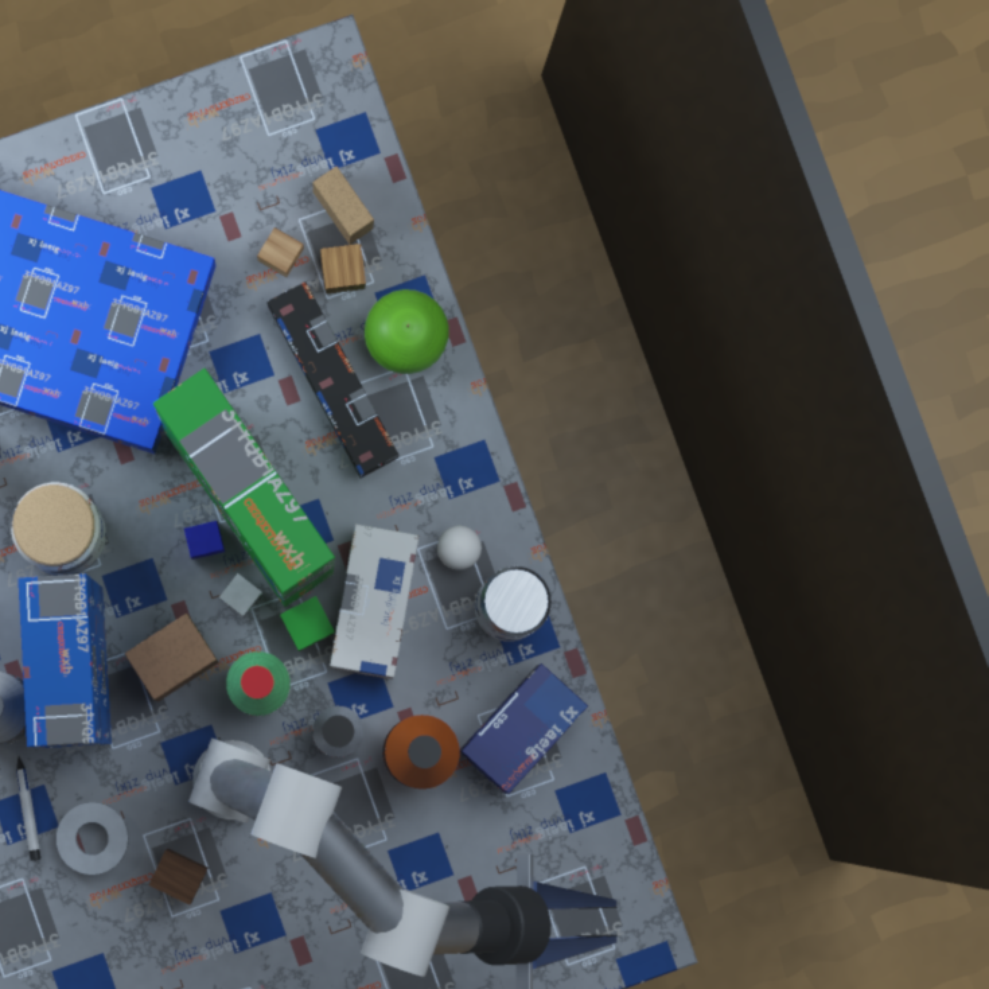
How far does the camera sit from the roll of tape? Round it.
307 centimetres.

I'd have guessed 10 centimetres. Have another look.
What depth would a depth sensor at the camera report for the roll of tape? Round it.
307 centimetres.

